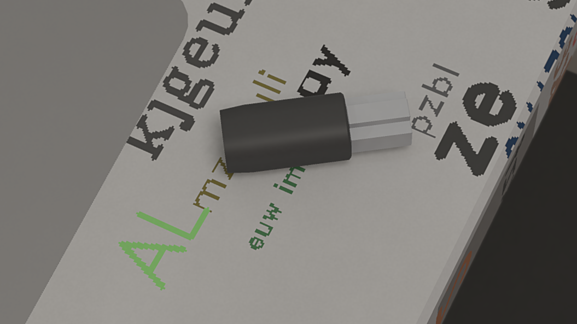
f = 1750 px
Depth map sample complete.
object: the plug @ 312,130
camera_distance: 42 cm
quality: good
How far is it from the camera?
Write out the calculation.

Distance ≈ 42.0 cm (from the question)
So the depth is 42.0 cm.
